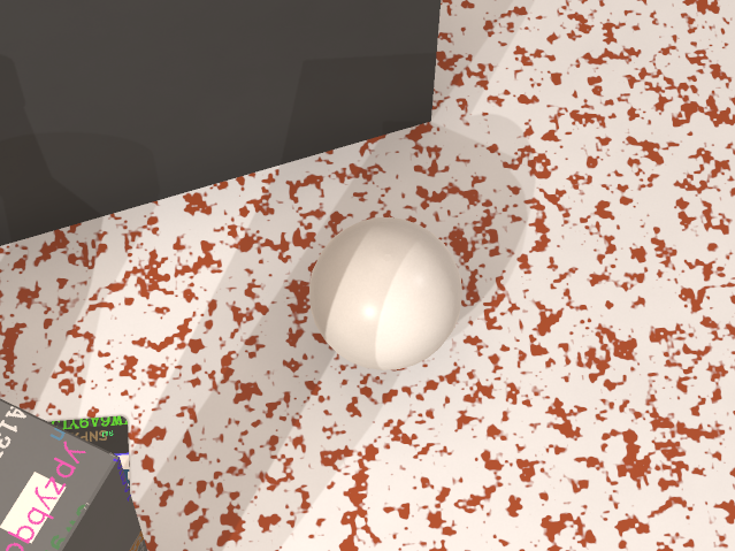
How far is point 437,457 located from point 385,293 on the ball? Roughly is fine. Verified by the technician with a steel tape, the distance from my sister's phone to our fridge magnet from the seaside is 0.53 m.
0.07 m

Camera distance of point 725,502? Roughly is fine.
0.66 m

